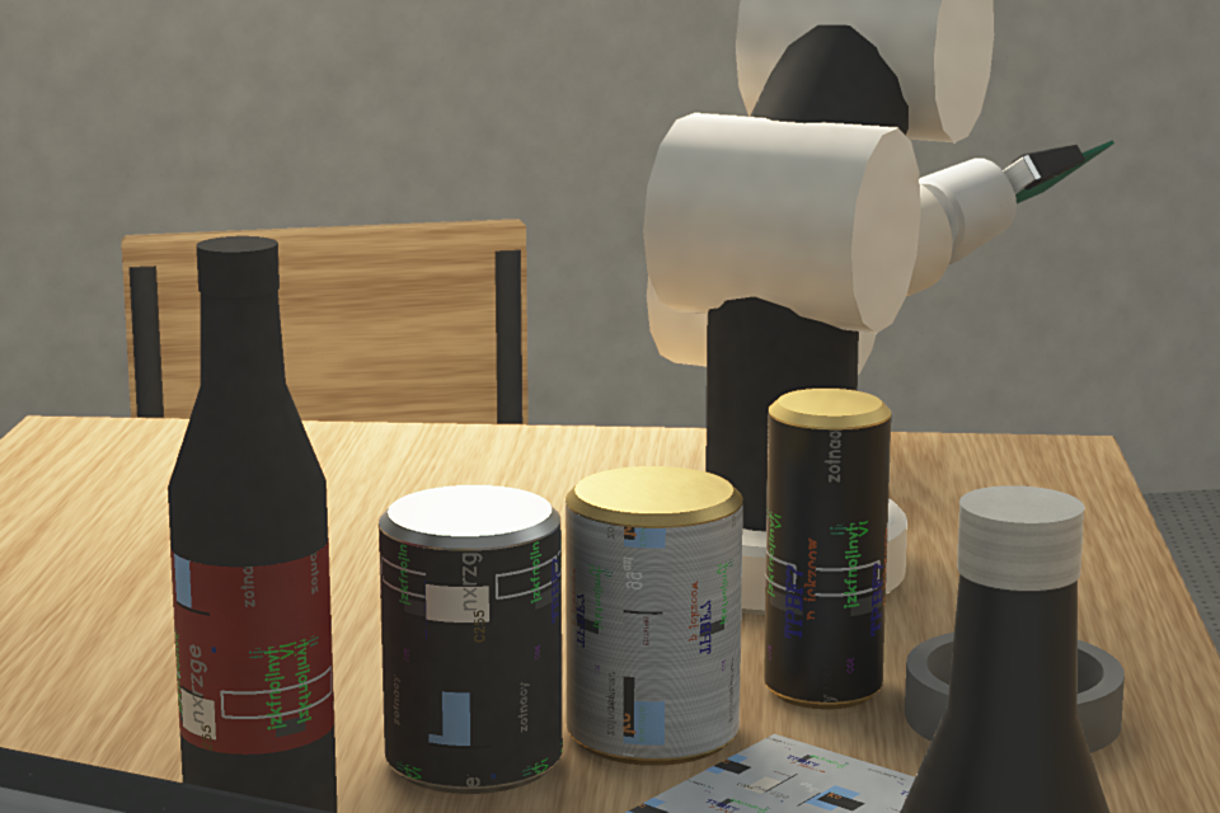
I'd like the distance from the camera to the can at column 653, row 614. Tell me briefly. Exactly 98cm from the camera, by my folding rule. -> Using the given value, 98cm.
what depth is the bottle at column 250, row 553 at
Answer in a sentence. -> The camera is 89.4cm from the bottle at column 250, row 553.
